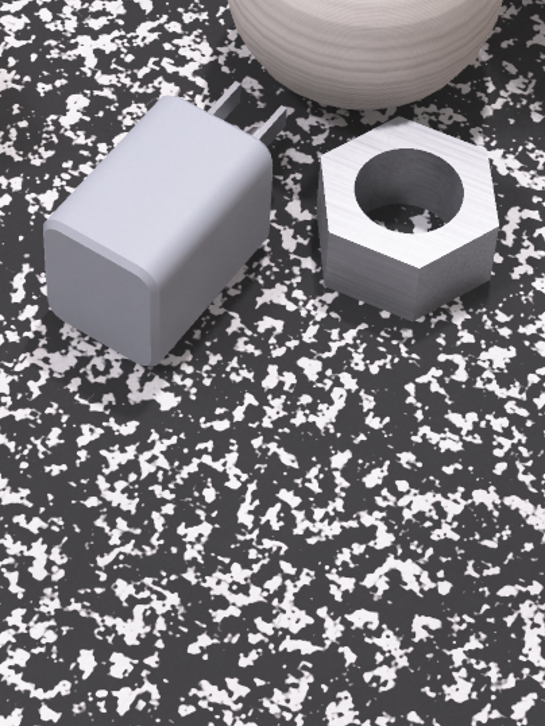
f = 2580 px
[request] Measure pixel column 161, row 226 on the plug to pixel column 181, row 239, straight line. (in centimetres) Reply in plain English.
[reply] Approximately 0.5cm.
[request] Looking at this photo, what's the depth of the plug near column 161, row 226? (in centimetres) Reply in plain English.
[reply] Estimated at 55.5cm.
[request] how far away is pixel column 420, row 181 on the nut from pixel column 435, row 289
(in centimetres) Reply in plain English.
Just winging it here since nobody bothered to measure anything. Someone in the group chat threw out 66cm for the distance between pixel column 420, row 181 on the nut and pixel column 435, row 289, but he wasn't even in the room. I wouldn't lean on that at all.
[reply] Close to 3.1cm.
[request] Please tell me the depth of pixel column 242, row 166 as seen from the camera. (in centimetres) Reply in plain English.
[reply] Maybe 56.6cm.
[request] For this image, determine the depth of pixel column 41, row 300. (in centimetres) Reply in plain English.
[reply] I'd estimate 58.7cm.
